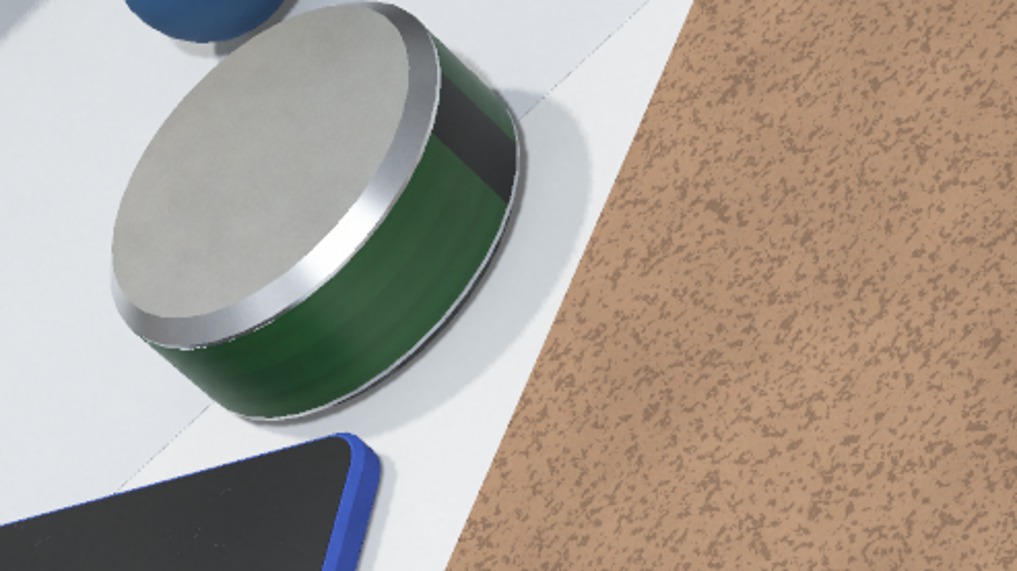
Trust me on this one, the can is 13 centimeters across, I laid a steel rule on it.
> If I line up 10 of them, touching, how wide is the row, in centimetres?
130 cm
